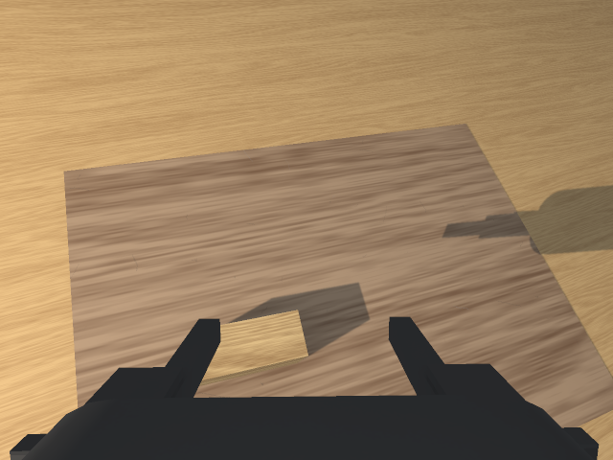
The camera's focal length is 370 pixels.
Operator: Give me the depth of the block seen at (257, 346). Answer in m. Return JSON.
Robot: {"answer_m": 0.243}
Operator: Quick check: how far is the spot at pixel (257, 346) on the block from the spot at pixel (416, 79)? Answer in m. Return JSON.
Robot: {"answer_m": 0.381}
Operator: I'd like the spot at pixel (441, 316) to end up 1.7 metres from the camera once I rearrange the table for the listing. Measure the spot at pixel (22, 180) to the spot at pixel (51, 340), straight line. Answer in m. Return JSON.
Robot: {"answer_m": 0.138}
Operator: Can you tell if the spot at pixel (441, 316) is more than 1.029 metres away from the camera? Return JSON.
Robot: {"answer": false}
